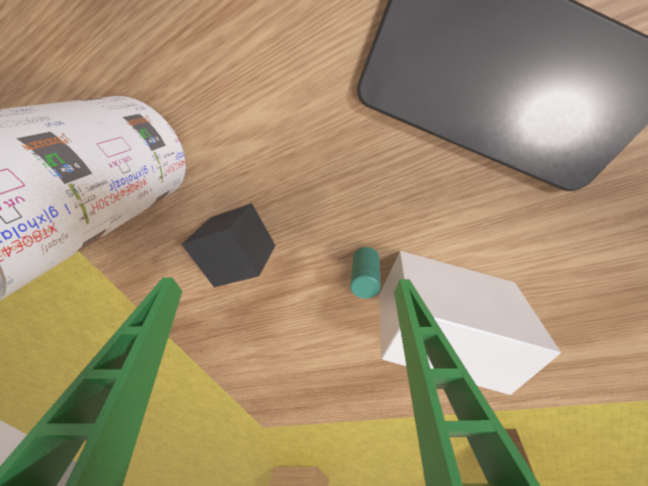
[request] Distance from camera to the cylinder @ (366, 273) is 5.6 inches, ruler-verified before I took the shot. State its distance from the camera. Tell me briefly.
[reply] No need to estimate: it's 5.6 inches.
